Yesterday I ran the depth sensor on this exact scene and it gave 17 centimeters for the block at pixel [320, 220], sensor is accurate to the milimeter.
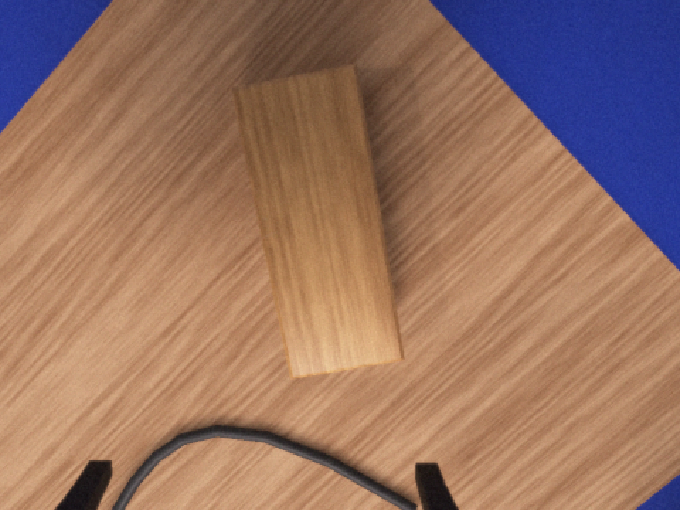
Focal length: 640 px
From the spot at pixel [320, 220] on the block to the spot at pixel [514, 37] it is 8 centimeters.
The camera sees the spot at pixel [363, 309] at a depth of 17.6 centimeters.
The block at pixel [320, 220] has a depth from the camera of 17 centimeters.
